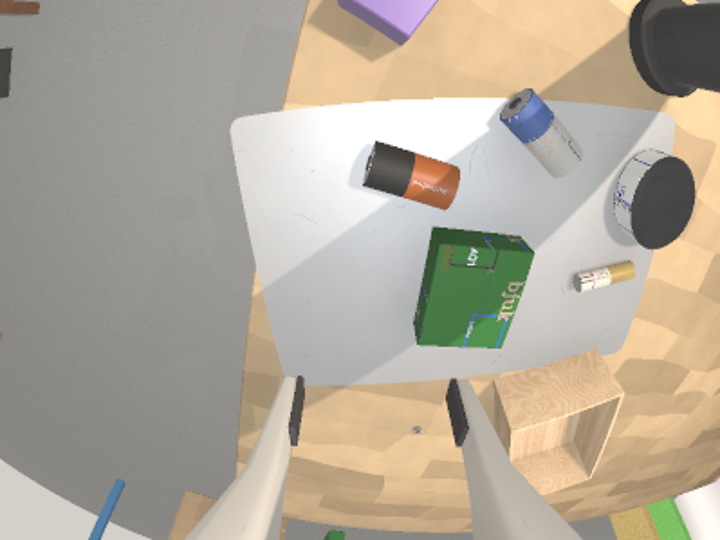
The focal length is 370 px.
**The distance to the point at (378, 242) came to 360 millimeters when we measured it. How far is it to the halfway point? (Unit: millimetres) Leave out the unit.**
180

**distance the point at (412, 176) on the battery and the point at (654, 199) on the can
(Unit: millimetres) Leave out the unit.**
257

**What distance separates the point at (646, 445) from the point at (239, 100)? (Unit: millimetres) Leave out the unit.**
1544

